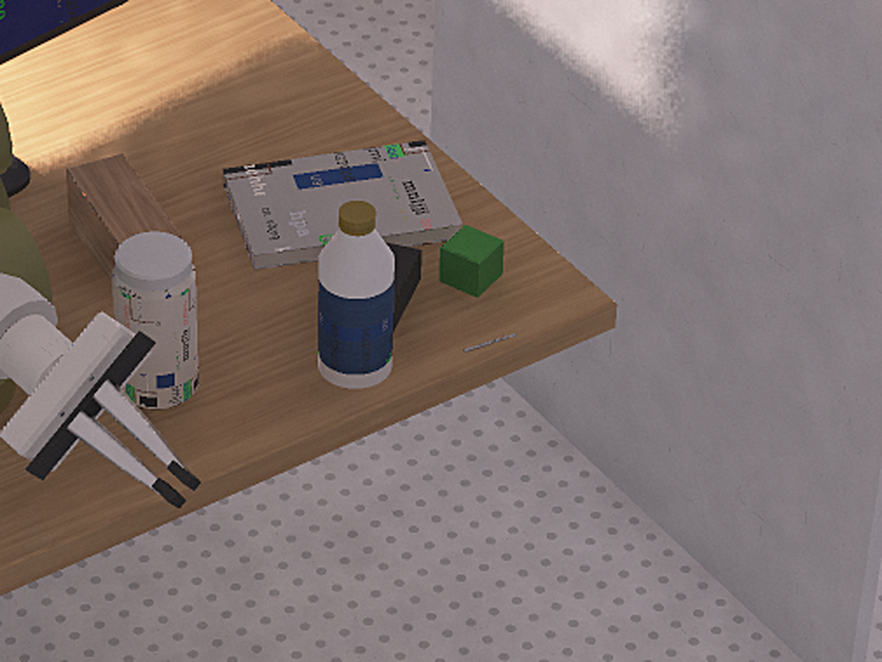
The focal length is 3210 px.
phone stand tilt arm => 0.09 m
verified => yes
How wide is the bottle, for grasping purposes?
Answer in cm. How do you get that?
Distance from the camera ~ 258.4 cm
Opposite edges: (318, 295), (392, 295)
Size in the image = 392 - 318 = 74 px
Actual size = distance from the camera * size in the image / focal length = 258.4 * 74 / 3210 = 6.0 cm
